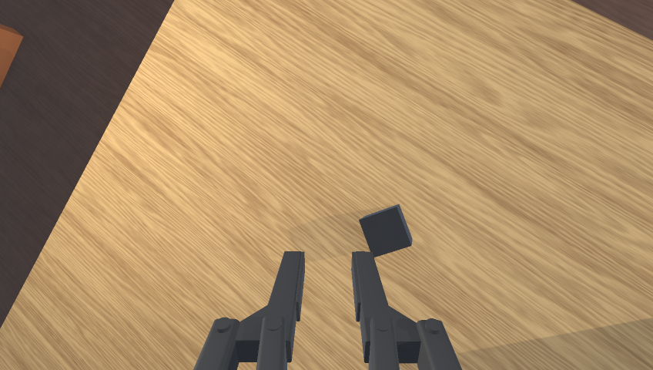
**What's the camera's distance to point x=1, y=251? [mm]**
Maybe 1834 mm.

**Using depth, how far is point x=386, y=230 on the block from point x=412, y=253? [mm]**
Looks like 59 mm.

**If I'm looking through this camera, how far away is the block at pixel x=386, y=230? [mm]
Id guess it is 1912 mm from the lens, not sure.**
It's about 344 mm away.

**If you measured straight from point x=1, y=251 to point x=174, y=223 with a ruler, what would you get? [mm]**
It comes to 2114 mm.

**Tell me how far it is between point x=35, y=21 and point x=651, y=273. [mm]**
Straight line: 2510 mm.

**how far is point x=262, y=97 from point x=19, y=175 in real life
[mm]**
approx 2080 mm

